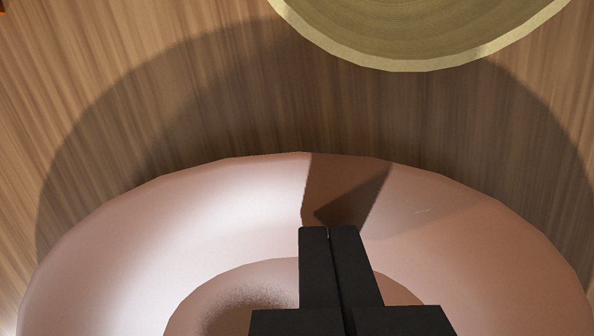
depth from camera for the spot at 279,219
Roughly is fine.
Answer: 11 centimetres
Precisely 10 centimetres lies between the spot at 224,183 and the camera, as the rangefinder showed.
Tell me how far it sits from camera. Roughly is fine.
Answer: 10 centimetres
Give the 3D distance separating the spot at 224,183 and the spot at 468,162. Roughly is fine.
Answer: 10 centimetres
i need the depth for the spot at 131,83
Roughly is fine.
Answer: 11 centimetres
